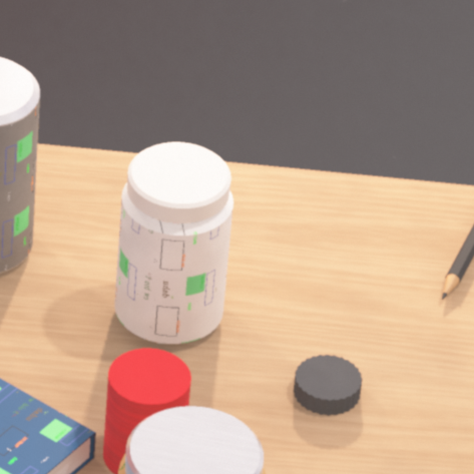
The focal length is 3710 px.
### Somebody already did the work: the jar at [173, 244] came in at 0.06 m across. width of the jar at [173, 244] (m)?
0.06

